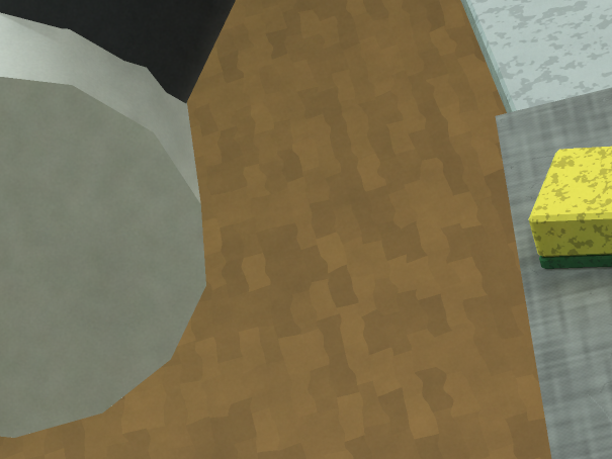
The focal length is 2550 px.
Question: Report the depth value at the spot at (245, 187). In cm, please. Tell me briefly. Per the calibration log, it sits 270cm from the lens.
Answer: 270cm, as you mentioned.

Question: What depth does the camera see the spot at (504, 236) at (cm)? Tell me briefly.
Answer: The depth is 249cm.

